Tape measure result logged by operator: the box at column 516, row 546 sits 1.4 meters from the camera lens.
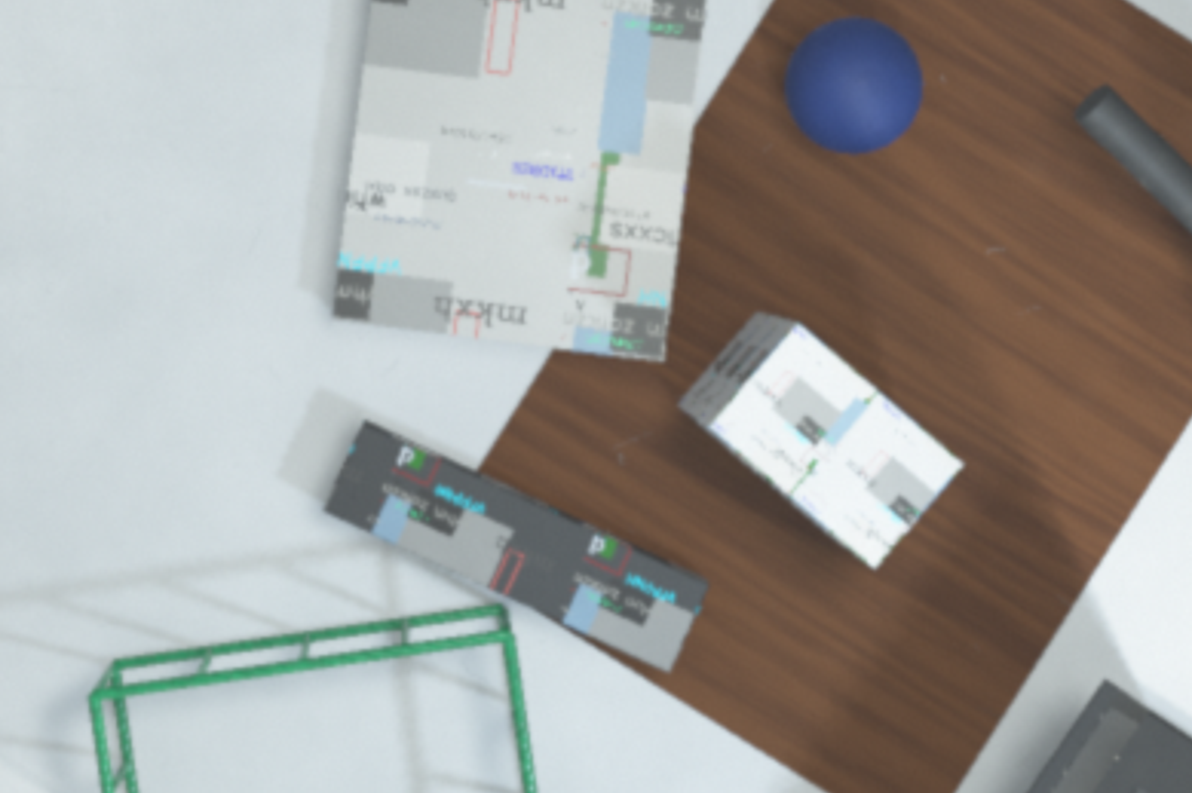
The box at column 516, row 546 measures 0.05 meters across.
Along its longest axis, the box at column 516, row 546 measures 0.17 meters.
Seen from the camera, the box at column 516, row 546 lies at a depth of 1.4 meters.
